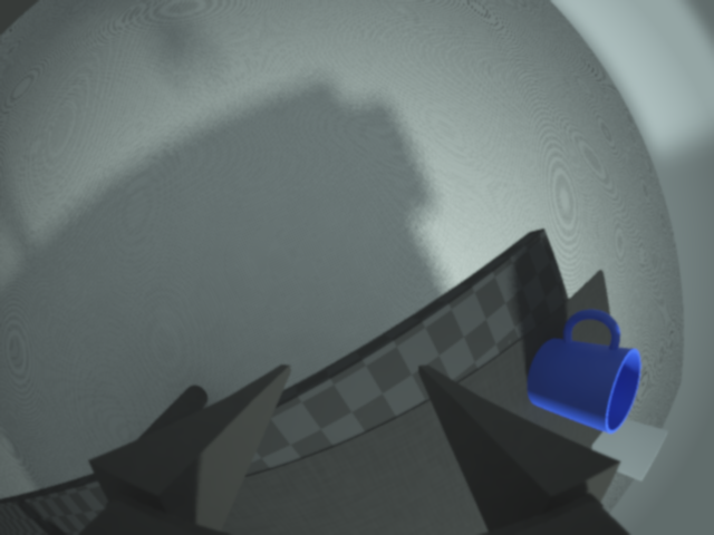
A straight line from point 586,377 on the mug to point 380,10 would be 1912 millimetres long.
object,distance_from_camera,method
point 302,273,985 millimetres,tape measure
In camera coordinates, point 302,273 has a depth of 985 millimetres.
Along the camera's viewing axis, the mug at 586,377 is 180 millimetres out.
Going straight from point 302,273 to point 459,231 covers 676 millimetres.
